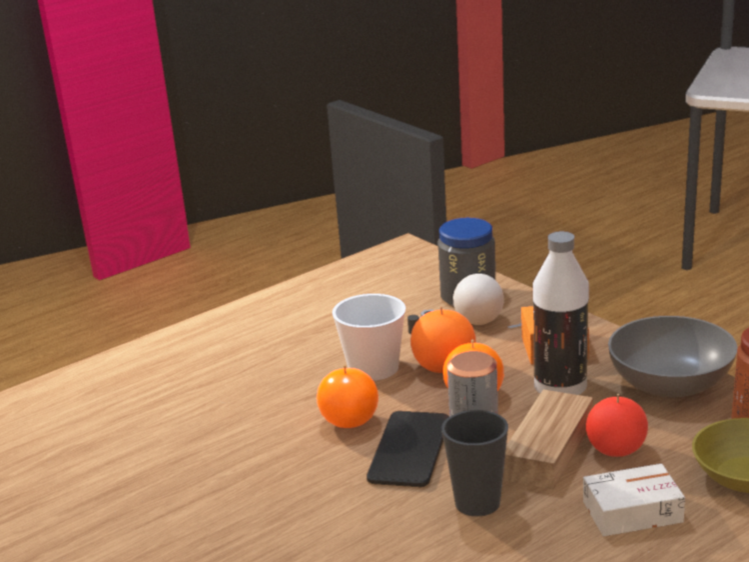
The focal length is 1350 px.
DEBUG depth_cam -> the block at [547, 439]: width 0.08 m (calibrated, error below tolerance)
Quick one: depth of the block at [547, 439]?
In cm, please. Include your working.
True size ≈ 8.0 cm, as given
Edge pixels: (521, 423), (573, 453)
Size in pixels = sqrt((573 - 521)^2 + (453 - 423)^2) = 60 px
Depth = focal length * true size / size in pixels = 1350 * 8.0 / 60 = 180.0 cm
